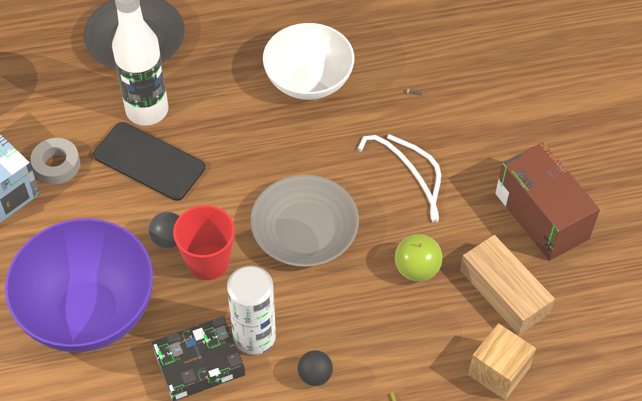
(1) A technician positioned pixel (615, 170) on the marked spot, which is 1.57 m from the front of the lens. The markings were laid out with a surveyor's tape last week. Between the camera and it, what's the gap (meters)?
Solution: 1.57 m.
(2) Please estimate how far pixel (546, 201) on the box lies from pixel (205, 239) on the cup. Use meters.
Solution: 0.4 m.
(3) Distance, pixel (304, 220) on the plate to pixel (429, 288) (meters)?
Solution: 0.17 m.
